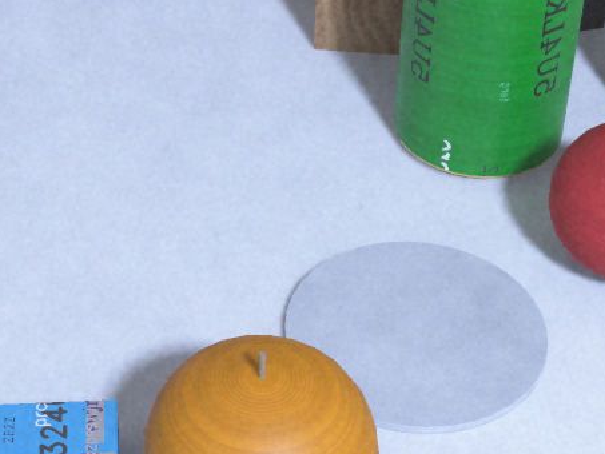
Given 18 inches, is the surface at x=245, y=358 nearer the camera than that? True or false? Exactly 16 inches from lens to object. True
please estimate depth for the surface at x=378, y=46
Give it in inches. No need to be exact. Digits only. 23
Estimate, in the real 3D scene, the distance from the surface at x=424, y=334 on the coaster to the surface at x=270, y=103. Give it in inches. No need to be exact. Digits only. 5
